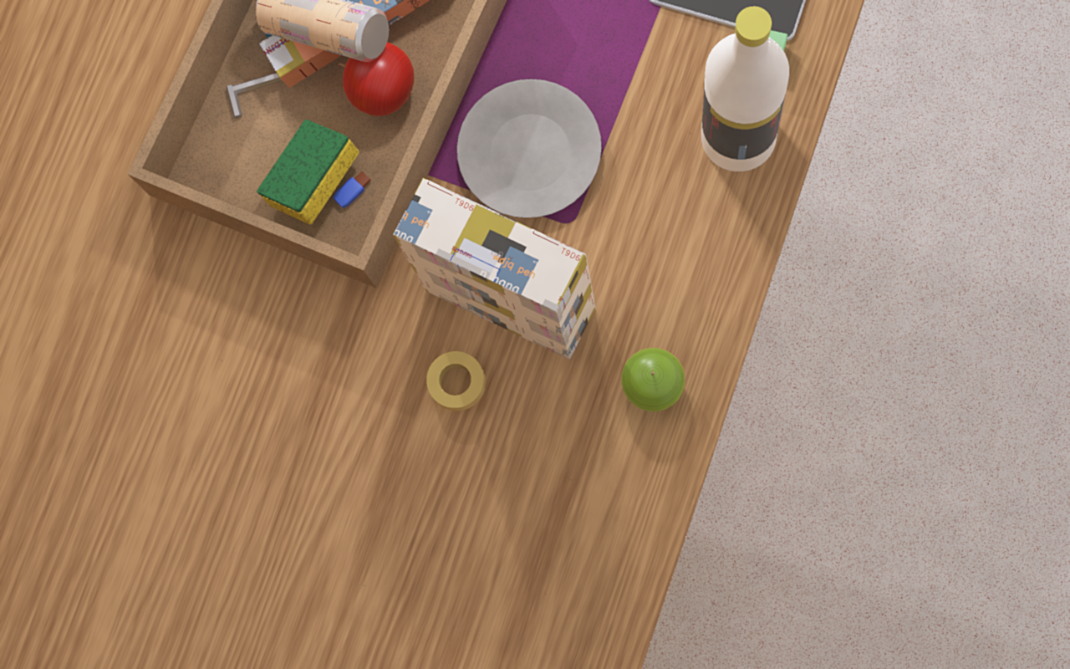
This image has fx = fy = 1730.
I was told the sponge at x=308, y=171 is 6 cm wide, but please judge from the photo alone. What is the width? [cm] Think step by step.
Depth ~ 174.0 cm
Edge pixels: (282, 153), (334, 188)
Size in the image = sqrt((334 - 282)**2 + (188 - 153)**2) = 63 px
Physical size = depth * size in the image / focal length = 174.0 * 63 / 1730 = 6.3 cm
